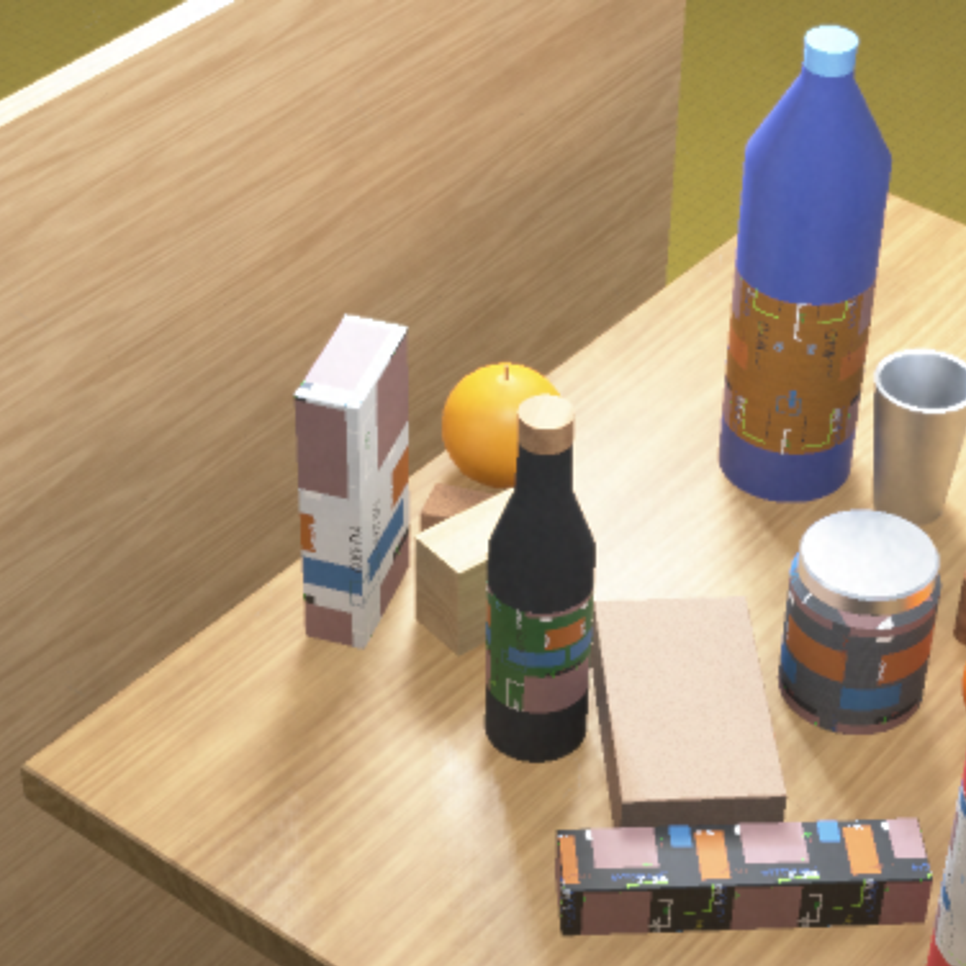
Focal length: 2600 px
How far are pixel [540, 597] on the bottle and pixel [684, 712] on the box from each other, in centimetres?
11 cm
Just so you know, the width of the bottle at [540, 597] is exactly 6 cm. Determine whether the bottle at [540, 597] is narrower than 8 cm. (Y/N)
Y
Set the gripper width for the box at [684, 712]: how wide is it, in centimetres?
10 cm
